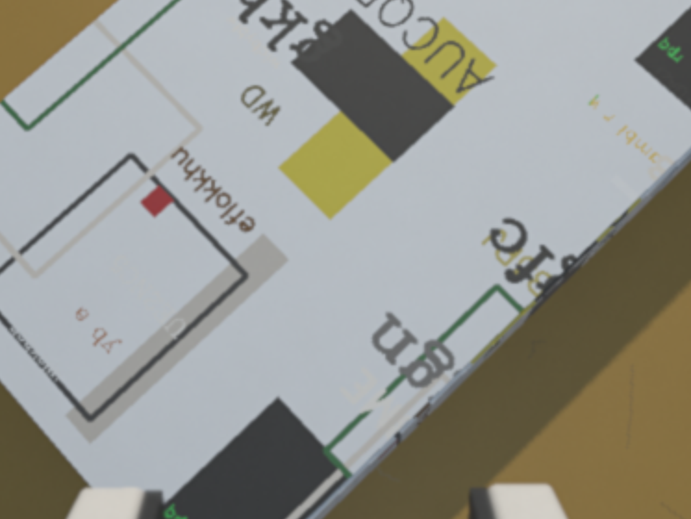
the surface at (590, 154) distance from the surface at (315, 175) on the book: 74 mm
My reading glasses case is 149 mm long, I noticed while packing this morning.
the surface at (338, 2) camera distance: 303 mm
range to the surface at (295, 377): 278 mm
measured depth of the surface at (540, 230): 284 mm
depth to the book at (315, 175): 291 mm
